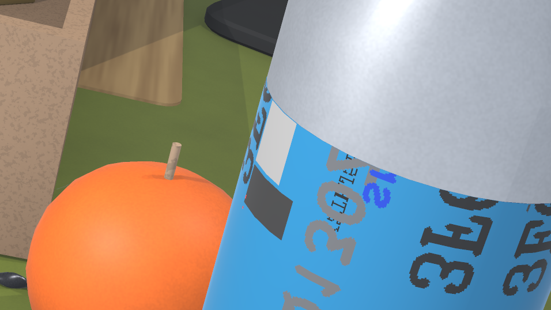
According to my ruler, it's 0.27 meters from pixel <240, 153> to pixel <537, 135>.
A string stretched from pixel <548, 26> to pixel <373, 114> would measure 0.03 meters.
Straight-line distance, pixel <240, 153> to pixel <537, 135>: 0.27 meters.
